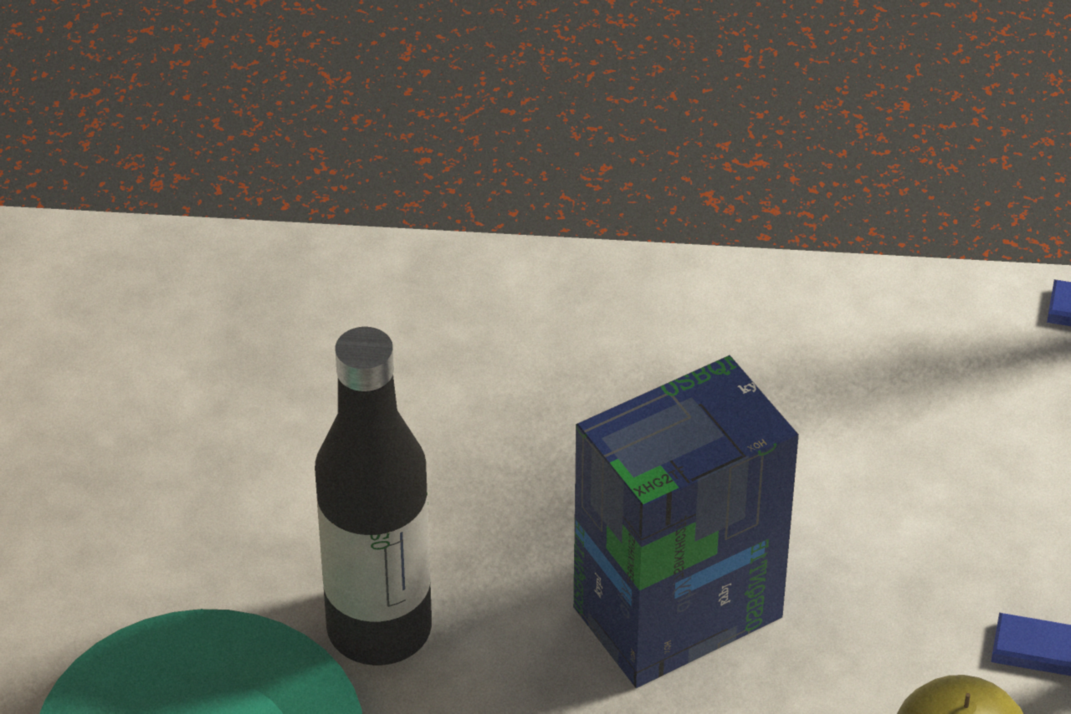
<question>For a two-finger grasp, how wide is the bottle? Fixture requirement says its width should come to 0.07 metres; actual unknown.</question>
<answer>About 0.06 metres across.</answer>
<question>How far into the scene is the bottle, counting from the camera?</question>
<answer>I'd estimate 1.79 metres.</answer>
